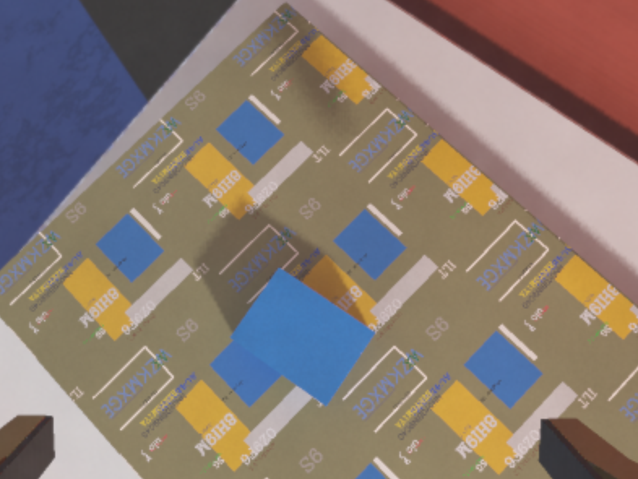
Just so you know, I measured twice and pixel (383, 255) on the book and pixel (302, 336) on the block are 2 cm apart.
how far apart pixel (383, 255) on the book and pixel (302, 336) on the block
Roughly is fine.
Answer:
2 cm.
